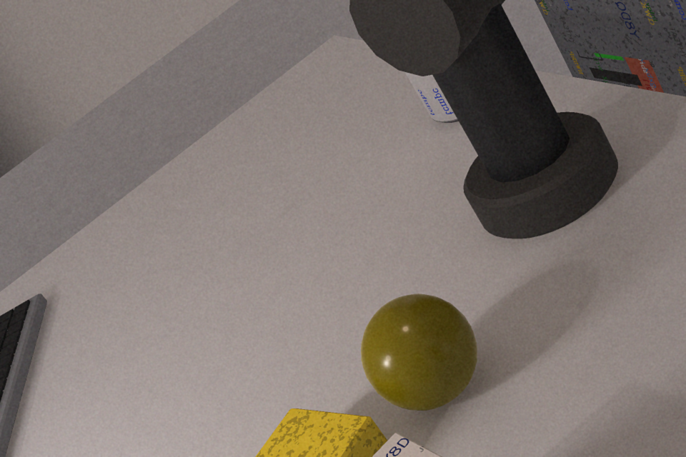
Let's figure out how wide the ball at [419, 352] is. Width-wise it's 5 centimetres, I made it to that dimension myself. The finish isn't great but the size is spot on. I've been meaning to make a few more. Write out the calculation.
Actual span ≈ 5.0 cm (as stated)
No estimate is needed, so the answer is 5.0 cm.
